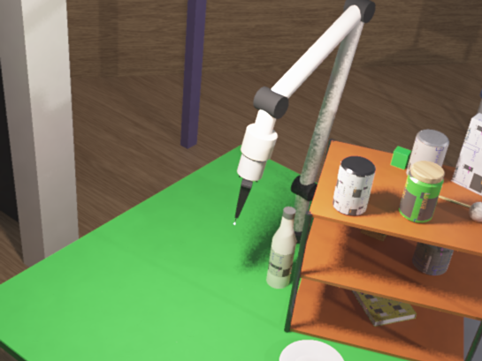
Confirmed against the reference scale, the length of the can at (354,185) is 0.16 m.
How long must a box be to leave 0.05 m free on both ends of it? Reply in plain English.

That comes to 0.26 m.

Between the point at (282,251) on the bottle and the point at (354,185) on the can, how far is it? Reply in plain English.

The distance from the point at (354,185) on the can to the point at (282,251) on the bottle is 0.46 m.

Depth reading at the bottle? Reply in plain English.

The scene depth at the bottle is 2.23 m.

